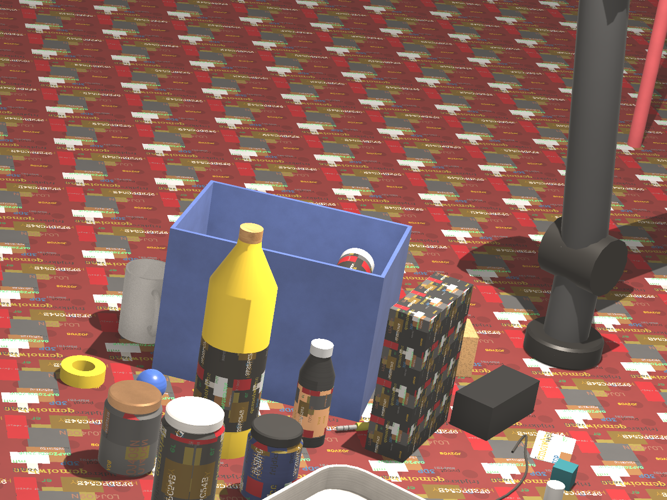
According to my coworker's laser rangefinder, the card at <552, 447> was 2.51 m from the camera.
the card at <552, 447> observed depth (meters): 2.51
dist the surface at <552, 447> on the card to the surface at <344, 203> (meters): 0.75
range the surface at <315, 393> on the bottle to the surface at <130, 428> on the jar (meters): 0.24
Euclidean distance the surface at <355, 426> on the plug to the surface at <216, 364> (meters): 0.23
